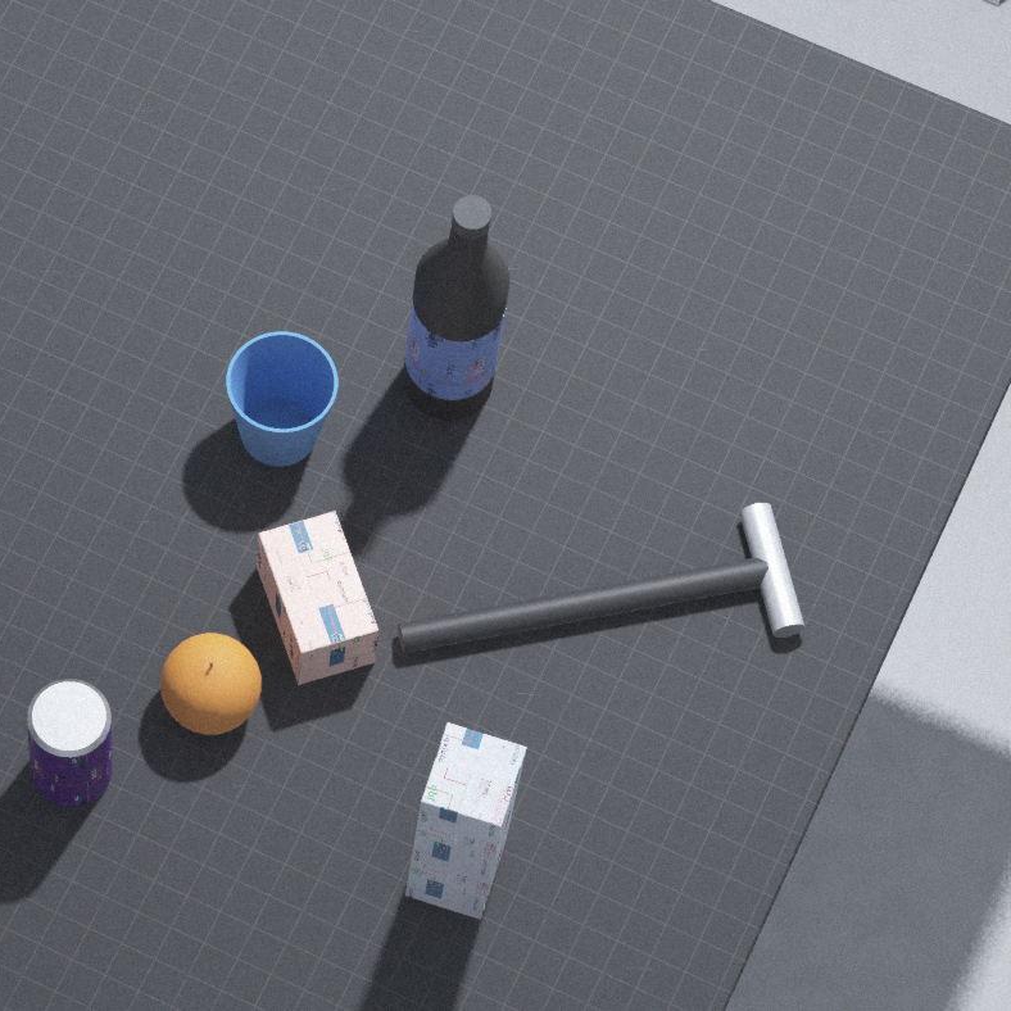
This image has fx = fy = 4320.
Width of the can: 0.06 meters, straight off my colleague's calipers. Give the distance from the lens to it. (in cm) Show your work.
Actual span ≈ 6.0 cm (given)
Endpoints: (29, 744), (111, 741)
Apparent span = √((111 - 29)² + (744 - 741)²) = 82 px
Distance from the camera = focal length · actual span / apparent span = 4320 · 6.0 / 82 = 316.1 cm
